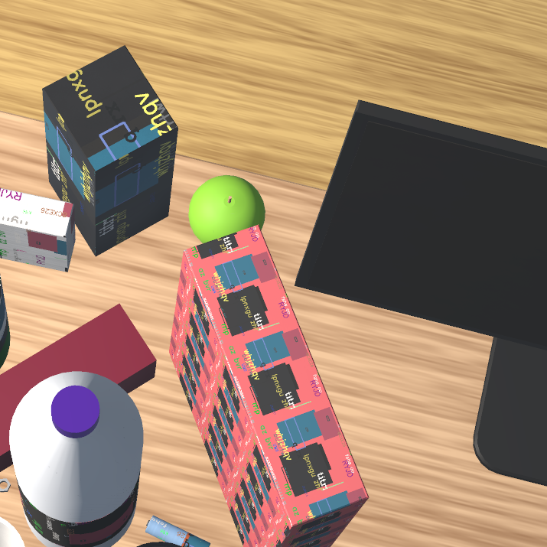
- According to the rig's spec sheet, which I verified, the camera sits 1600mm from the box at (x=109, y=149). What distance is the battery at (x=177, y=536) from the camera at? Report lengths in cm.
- 172.9 centimetres
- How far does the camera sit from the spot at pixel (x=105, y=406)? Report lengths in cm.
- 143 centimetres
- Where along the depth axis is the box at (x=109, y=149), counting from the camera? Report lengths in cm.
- 160 centimetres
